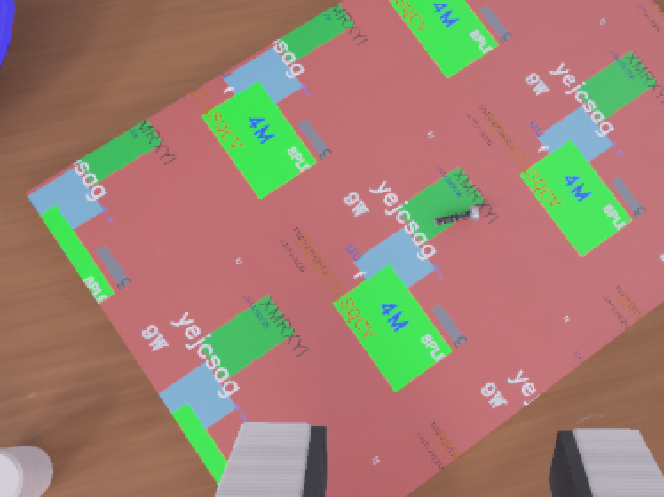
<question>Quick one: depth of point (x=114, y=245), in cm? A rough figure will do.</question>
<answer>27 cm</answer>
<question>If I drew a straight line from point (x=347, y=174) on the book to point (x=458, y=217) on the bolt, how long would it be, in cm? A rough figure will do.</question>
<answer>5 cm</answer>
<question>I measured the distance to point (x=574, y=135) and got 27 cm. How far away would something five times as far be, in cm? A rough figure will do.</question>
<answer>135 cm</answer>
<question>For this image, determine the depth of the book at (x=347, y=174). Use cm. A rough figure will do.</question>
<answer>27 cm</answer>
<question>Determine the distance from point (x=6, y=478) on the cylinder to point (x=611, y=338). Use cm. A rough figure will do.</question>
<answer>21 cm</answer>
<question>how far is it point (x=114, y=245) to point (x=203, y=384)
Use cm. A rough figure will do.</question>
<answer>6 cm</answer>
